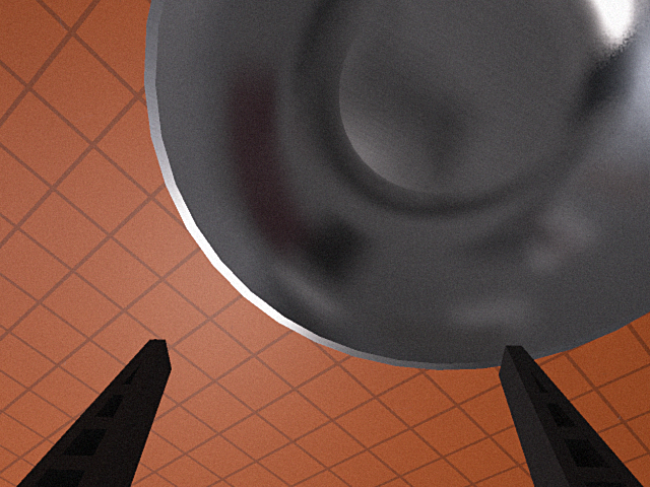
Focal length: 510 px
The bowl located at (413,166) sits 0.18 meters from the camera.
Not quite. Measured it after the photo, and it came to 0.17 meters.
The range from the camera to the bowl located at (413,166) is 0.17 meters.
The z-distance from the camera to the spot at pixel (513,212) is 0.173 meters.
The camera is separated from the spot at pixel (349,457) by 0.256 meters.
